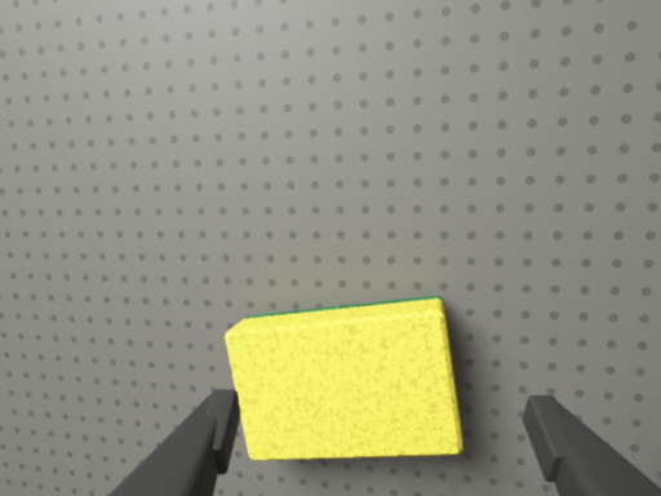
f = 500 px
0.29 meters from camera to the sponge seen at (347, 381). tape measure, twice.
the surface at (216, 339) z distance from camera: 0.35 meters
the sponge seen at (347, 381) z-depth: 0.29 meters
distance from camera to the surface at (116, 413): 0.37 meters
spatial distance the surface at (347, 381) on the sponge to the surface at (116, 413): 0.2 meters
